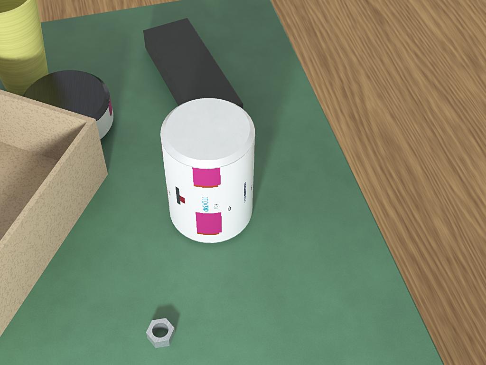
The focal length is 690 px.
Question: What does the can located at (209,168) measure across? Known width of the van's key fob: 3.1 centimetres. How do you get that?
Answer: Depth: about 55.5 cm
Endpoints: (164, 170), (253, 170)
Apparent size = 253 - 164 = 89 px
Real size = depth * apparent size / focal length = 55.5 * 89 / 690 = 7.2 cm
